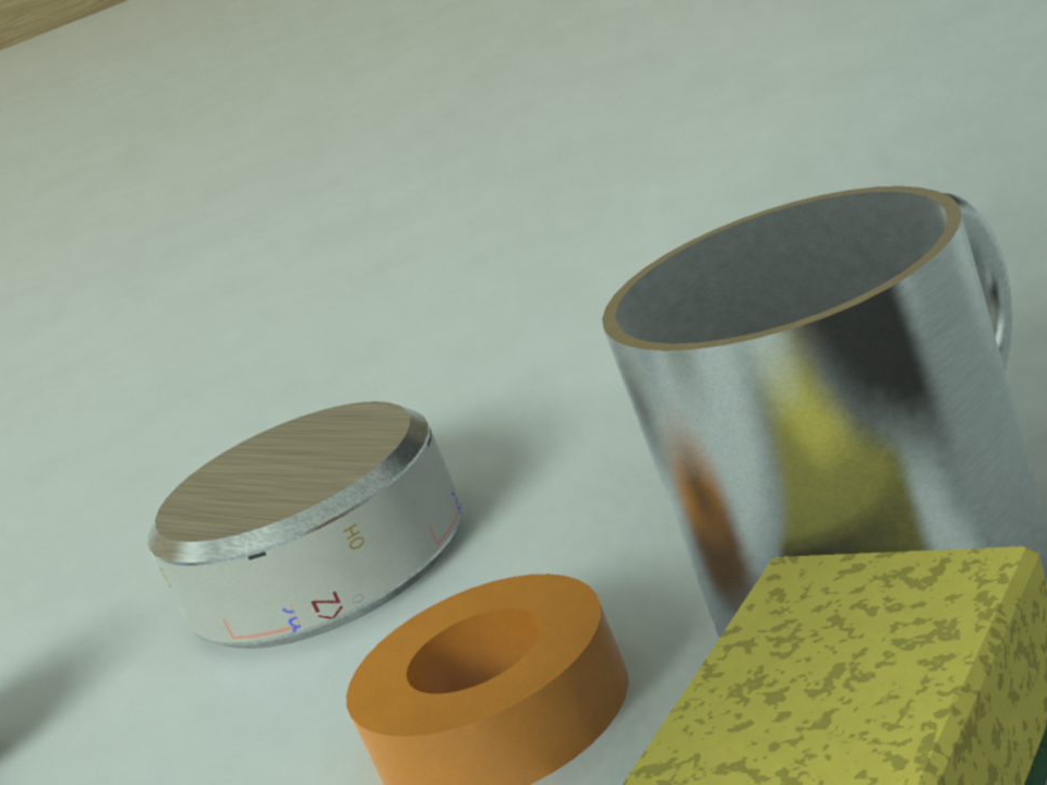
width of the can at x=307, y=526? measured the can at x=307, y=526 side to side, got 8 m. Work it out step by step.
8 m can't be right, so I'll go by the picture.
Distance: about 46.2 cm
Opposite edges: (173, 593), (443, 458)
Size in the image = sqrt((443 - 173)^2 + (593 - 458)^2) = 302 px
Focal length: about 1660 px
Physical size = distance * size in the image / focal length = 46.2 * 302 / 1660 = 8.4 cm
